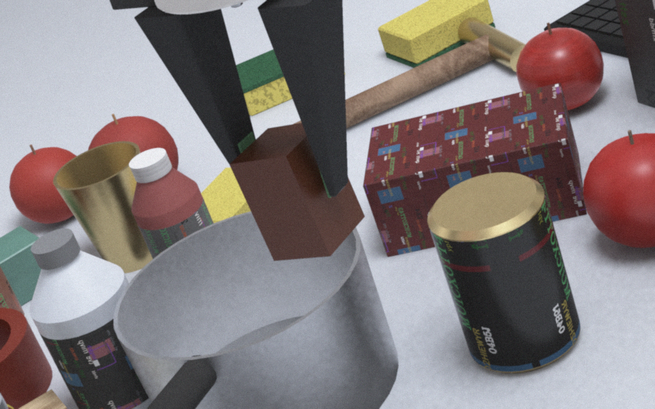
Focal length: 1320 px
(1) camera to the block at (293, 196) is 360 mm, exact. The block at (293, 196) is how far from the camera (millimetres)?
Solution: 360 mm
